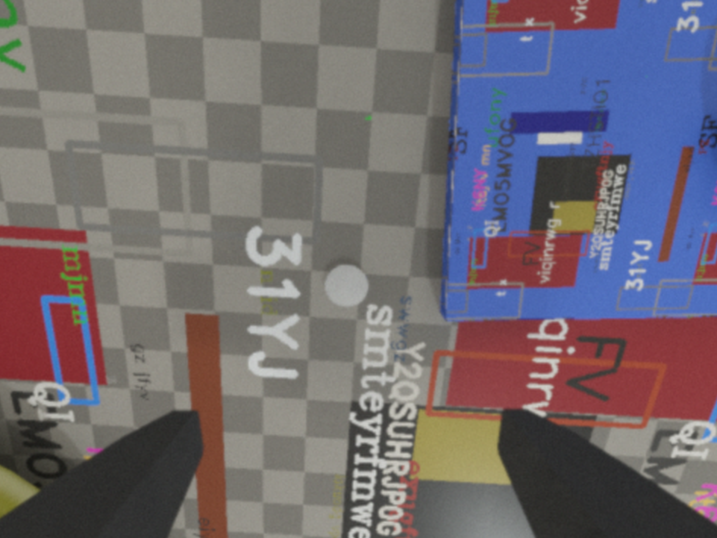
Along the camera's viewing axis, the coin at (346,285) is 173 mm out.
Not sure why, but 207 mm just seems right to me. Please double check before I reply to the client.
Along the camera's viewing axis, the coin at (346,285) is 173 mm out.
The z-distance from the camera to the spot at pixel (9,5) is 150 mm.
